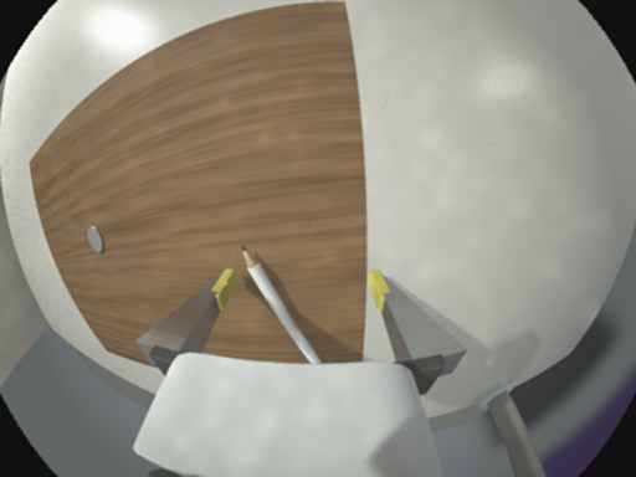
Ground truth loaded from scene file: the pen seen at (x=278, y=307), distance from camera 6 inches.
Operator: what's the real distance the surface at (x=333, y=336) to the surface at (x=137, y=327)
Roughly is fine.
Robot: 9 inches
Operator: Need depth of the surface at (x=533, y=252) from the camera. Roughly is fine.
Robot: 6 inches
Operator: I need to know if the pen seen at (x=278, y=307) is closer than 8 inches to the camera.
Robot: yep
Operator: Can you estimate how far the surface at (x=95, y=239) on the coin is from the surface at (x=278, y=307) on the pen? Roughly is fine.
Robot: 8 inches
